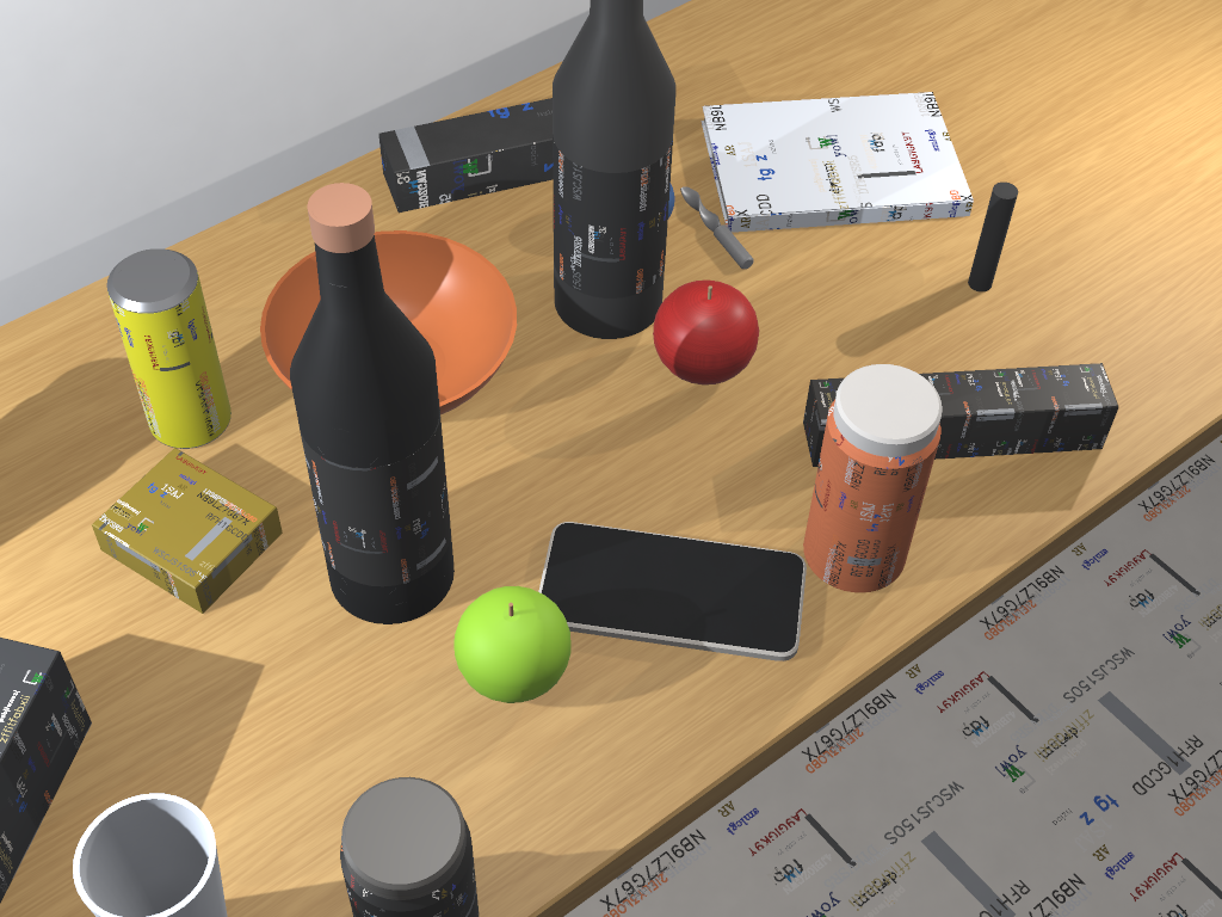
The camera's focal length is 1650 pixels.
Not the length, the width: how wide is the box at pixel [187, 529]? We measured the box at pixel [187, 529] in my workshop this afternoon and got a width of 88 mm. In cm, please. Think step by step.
Actual size ≈ 8.8 cm (as stated)
There's nothing to calculate: the width is 8.8 cm.
